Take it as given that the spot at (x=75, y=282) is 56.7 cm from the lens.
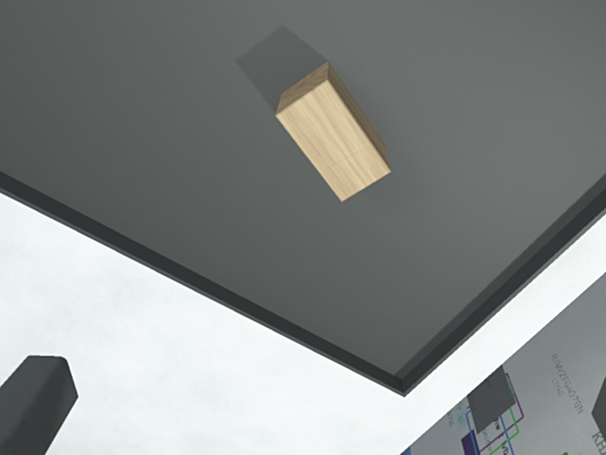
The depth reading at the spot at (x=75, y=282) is 56.7 cm.
